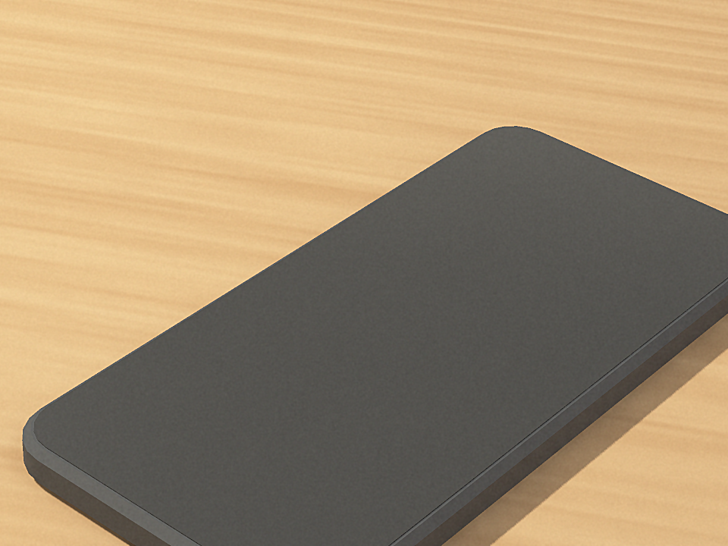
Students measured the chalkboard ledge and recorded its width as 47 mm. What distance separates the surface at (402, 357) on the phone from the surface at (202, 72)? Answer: about 123 mm
